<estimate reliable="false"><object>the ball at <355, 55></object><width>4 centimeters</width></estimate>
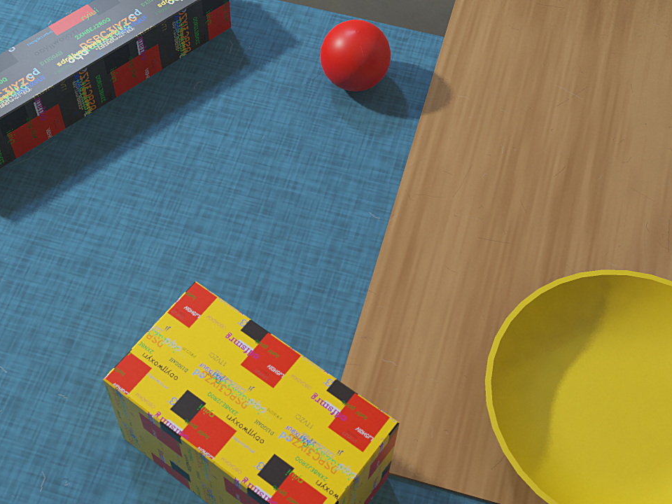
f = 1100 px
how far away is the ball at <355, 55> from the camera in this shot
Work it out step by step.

Physical span ≈ 4.2 cm
Edge pixels: (320, 55), (390, 55)
Apparent span = 390 - 320 = 70 px
Depth = focal length * physical span / apparent span = 1100 * 4.2 / 70 = 66.0 cm
